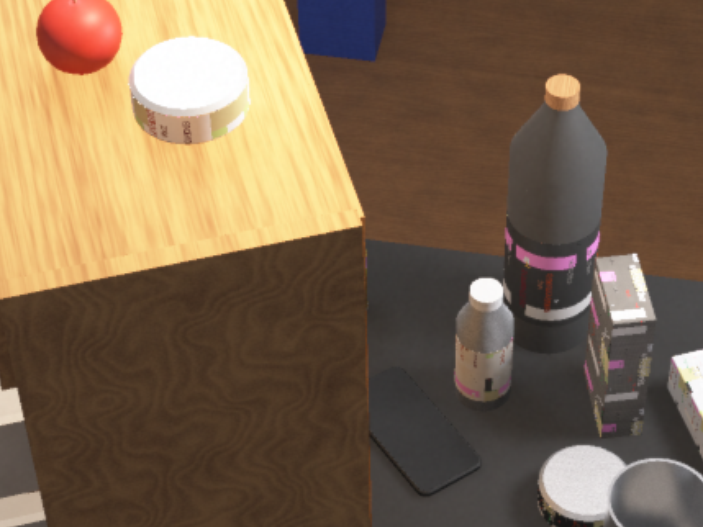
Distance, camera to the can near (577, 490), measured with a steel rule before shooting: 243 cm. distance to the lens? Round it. 243 cm.
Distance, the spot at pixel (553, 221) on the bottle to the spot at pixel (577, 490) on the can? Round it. 33 cm.
